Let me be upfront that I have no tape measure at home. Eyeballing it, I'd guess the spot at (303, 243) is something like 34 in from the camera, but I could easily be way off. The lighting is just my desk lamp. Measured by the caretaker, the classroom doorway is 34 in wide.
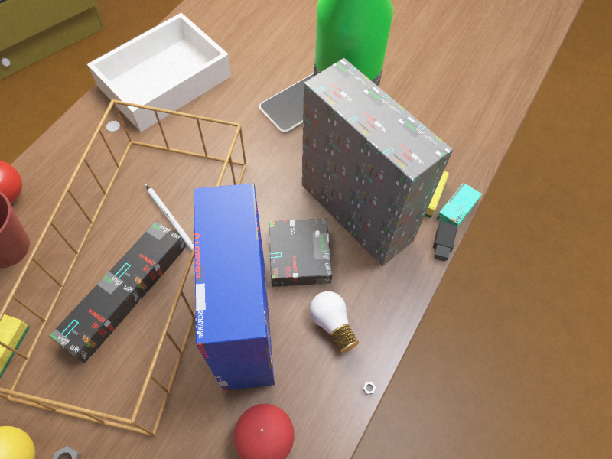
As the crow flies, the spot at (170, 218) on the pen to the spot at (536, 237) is 54 in.
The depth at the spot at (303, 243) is 27 in.
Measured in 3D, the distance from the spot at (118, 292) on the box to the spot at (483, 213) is 55 in.
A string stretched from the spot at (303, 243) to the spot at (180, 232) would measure 7 in.
